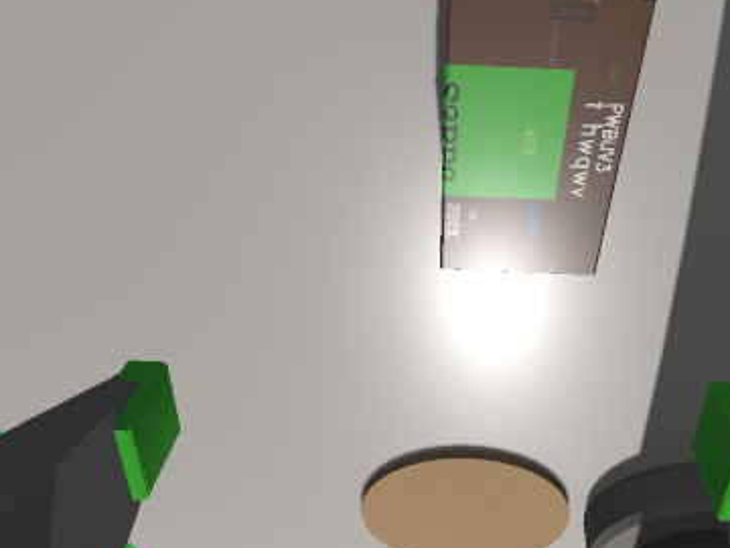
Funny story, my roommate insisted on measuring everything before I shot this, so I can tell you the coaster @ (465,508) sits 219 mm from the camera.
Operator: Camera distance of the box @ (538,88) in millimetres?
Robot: 97
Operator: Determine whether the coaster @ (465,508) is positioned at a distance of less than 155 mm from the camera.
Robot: no
